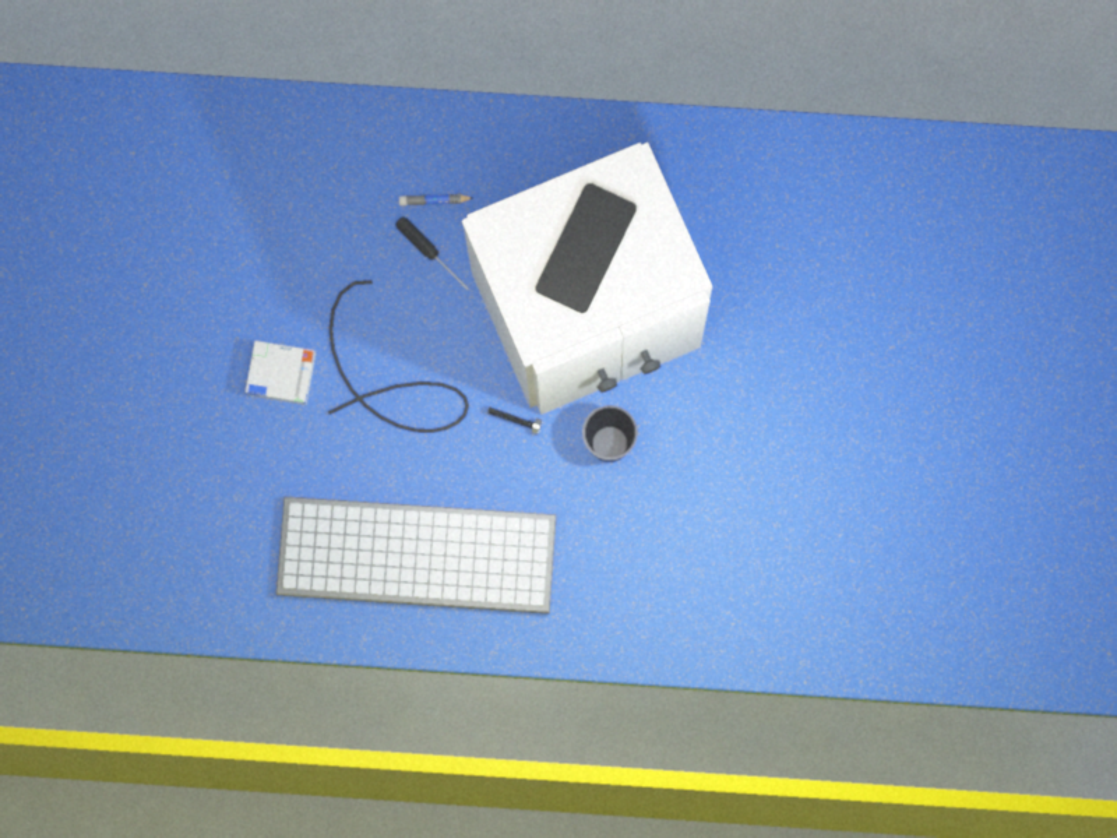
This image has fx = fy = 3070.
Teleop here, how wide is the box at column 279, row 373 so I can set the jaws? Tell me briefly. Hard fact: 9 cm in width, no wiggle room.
9 cm
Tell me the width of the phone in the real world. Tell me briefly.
8 cm wide.
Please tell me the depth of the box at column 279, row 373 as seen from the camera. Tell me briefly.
458 cm from the camera.
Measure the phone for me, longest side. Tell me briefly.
18 cm end to end.
